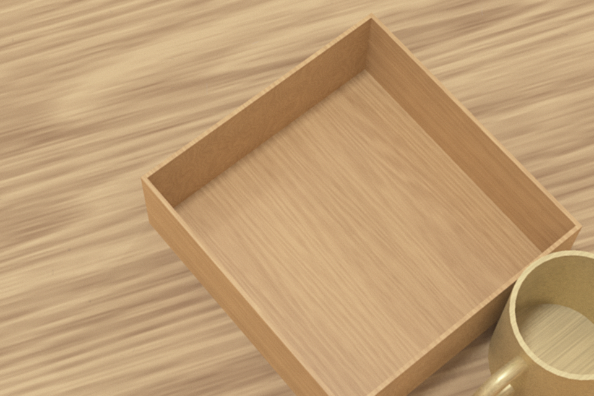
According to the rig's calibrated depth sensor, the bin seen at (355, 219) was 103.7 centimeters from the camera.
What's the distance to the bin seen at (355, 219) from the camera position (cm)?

103.7 cm

